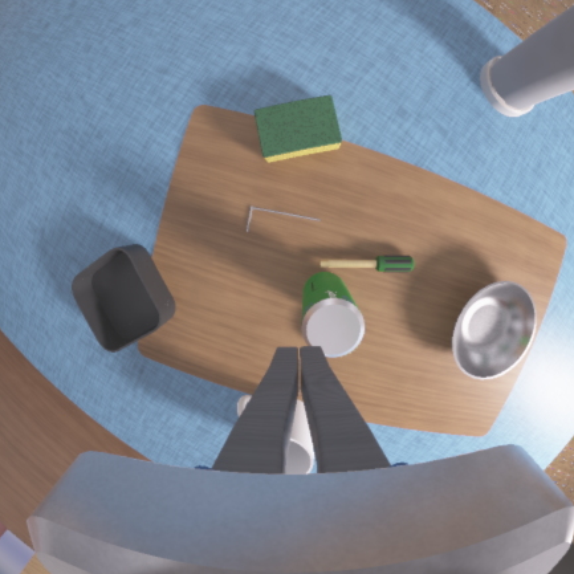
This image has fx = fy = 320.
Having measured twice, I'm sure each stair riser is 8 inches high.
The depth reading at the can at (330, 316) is 10 inches.
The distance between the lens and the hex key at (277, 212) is 15 inches.
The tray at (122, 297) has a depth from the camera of 16 inches.
